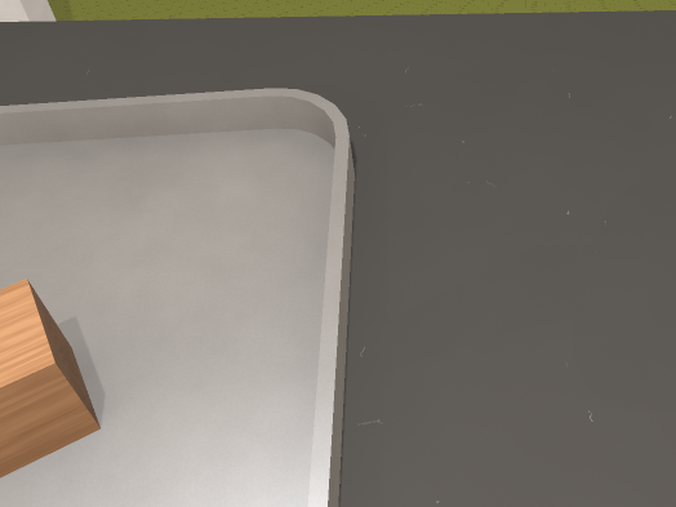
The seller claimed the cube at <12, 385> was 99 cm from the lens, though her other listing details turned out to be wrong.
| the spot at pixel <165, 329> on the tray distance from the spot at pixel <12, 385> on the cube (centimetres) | 6.7 |
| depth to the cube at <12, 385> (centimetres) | 23.7 |
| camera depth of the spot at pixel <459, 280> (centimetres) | 29.6 |
